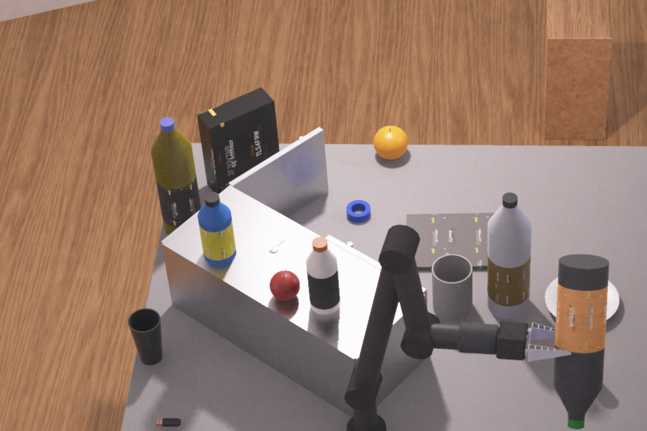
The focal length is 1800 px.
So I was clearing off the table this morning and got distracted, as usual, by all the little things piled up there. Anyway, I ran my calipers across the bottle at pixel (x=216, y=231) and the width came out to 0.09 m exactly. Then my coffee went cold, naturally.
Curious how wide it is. 0.09 m.
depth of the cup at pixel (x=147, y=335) Roughly 4.88 m.
